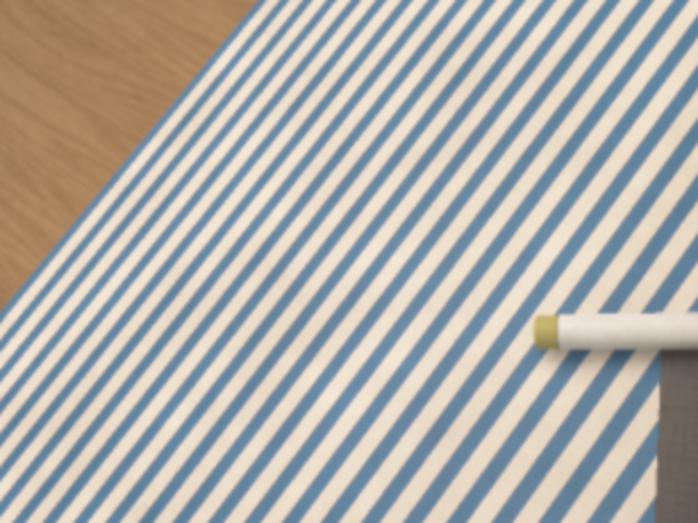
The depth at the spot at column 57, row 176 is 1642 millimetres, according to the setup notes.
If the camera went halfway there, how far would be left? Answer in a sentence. That comes to 821 millimetres.
